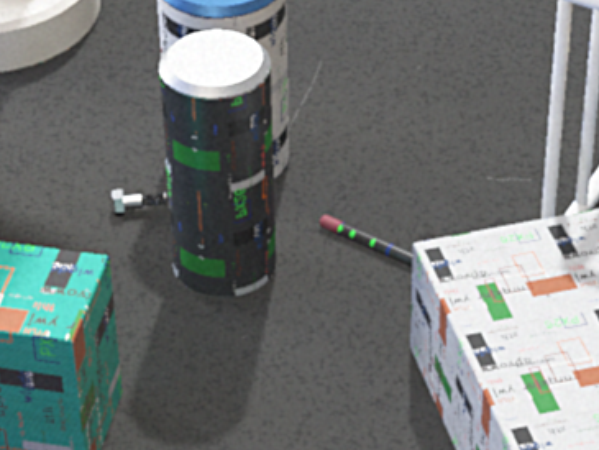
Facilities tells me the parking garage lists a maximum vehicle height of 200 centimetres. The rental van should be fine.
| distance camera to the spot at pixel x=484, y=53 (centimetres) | 122.3 |
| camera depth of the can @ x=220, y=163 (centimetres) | 100 |
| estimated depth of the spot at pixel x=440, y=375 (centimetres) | 98.1 |
